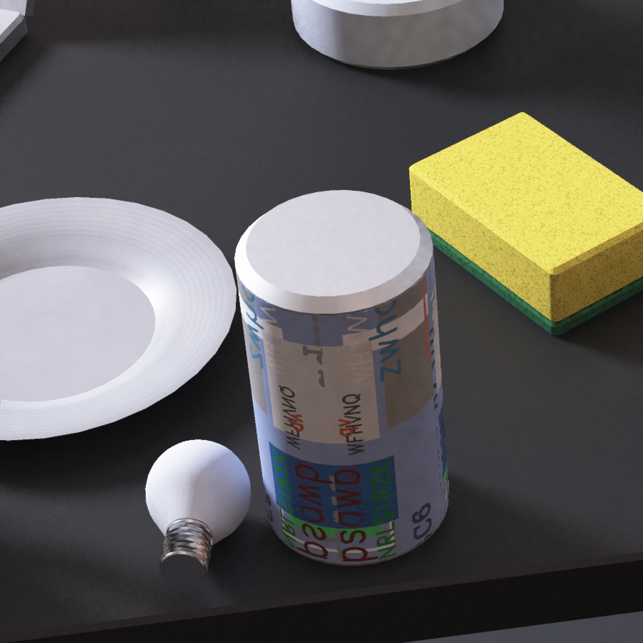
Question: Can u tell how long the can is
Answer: ~5.2 inches.

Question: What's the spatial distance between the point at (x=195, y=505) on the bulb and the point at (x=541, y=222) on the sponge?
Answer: ~7.7 inches.

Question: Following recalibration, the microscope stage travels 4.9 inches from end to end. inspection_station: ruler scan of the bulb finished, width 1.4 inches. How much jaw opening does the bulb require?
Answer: 1.4 inches.

